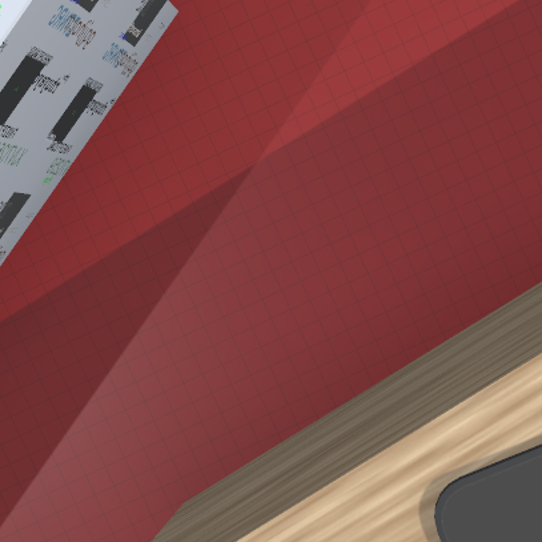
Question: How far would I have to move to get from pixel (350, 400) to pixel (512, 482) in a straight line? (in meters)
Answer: Just about 0.254 meters.

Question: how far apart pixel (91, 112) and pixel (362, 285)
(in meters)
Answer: My estimate is 0.124 meters.

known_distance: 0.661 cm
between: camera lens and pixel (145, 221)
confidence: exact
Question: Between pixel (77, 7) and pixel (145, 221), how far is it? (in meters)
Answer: Just about 0.153 meters.

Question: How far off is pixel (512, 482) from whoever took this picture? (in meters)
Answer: That's 0.4 meters.

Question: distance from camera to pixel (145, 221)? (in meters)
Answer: Roughly 0.661 meters. The 0.661 cm figure must have the wrong number or unit.

